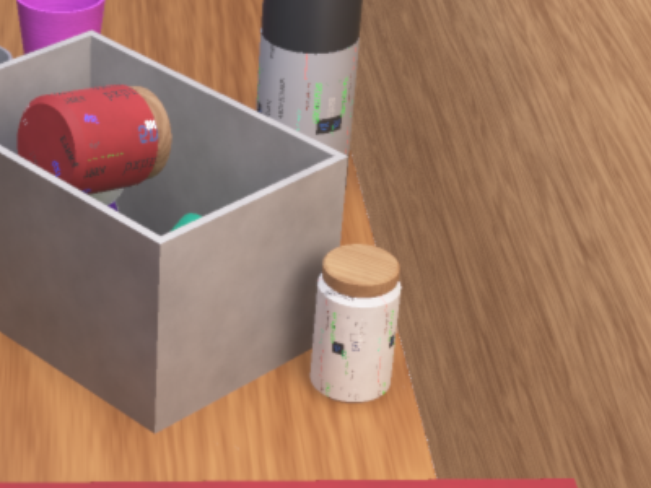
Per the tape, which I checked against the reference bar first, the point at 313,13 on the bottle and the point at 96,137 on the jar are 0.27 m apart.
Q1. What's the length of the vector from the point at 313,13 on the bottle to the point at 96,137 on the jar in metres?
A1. 0.27 m.

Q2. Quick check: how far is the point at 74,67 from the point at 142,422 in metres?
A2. About 0.36 m.

